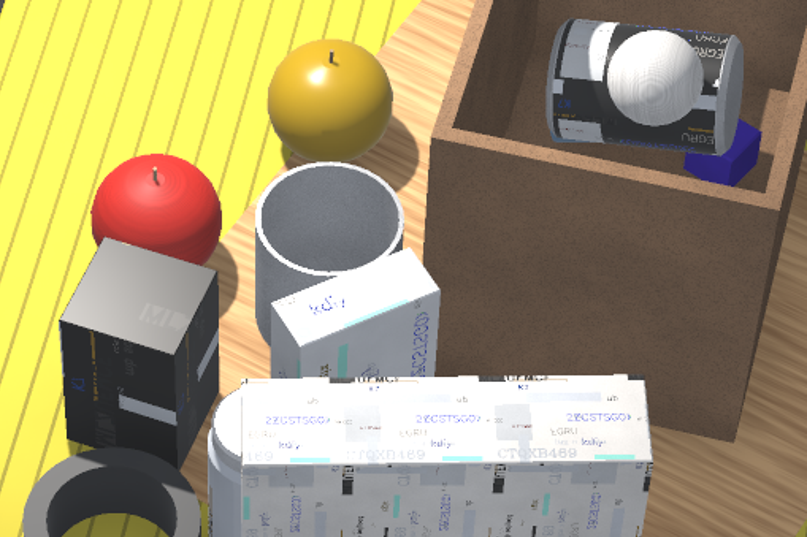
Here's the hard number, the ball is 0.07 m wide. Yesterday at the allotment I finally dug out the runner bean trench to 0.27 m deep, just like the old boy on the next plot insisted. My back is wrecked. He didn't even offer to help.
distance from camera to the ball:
2.47 m
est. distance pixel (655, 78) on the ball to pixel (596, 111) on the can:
0.1 m
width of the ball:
0.07 m
